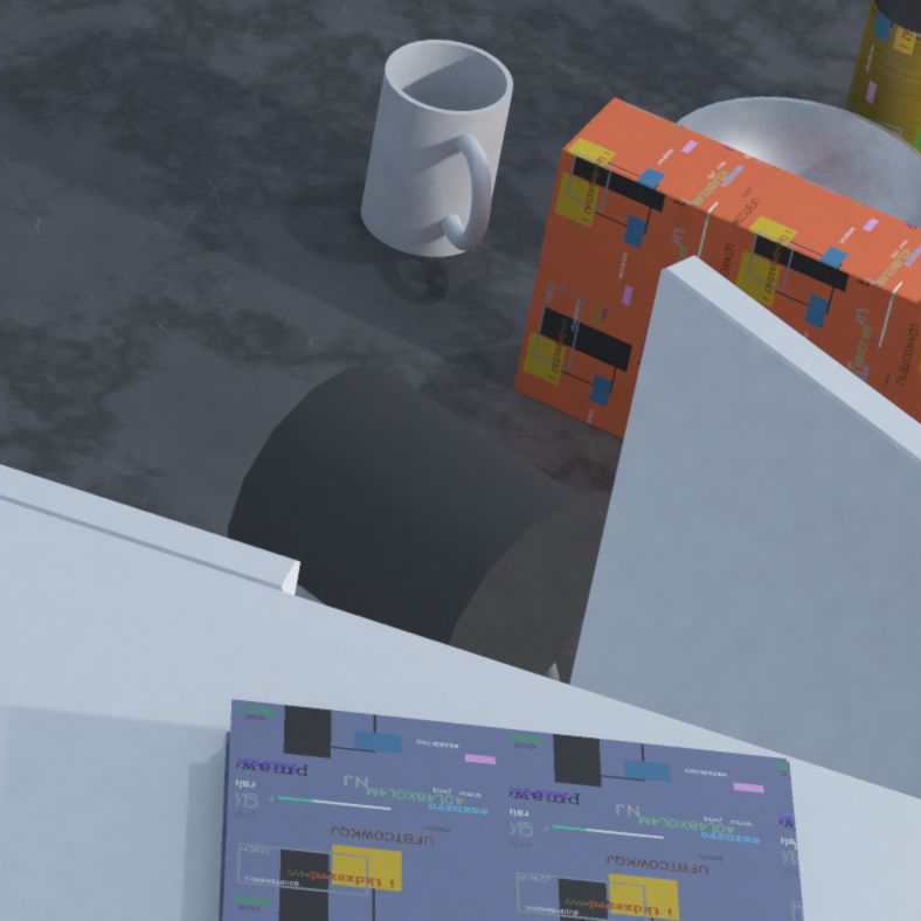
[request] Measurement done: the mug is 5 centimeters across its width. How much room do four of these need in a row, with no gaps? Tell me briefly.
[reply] It works out to 20 centimeters.
